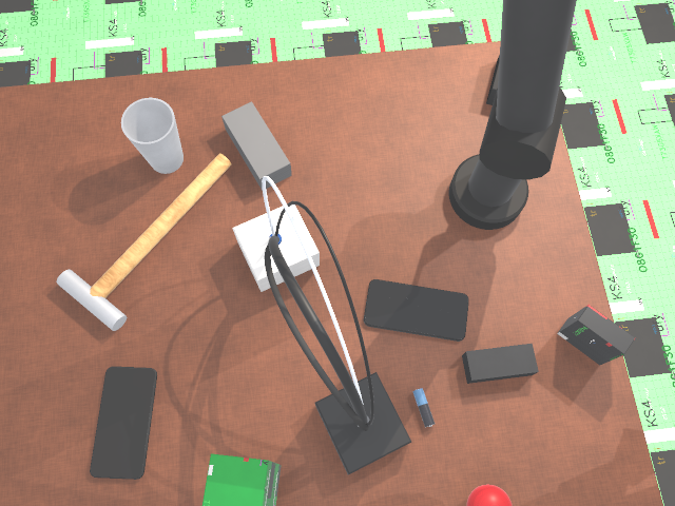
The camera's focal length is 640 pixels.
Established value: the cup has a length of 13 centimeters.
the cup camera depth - 113 centimeters
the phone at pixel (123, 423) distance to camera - 101 centimeters
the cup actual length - 13 centimeters
